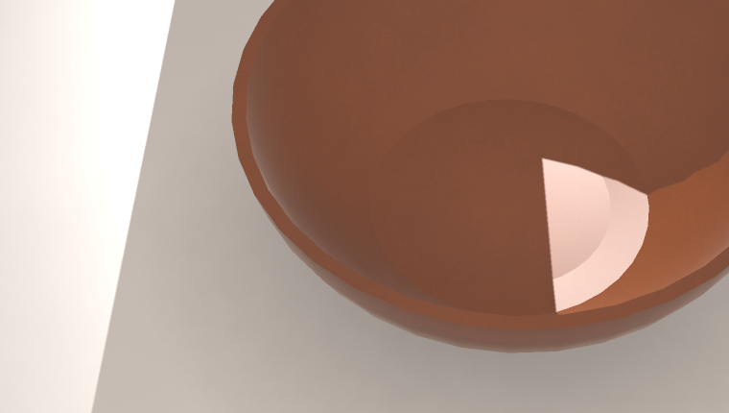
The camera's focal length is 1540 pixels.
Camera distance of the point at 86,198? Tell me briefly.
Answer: 35.9cm or so.
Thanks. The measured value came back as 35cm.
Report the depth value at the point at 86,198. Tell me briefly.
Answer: It's 35cm away.
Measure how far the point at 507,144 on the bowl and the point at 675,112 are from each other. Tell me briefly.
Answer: 3.8cm
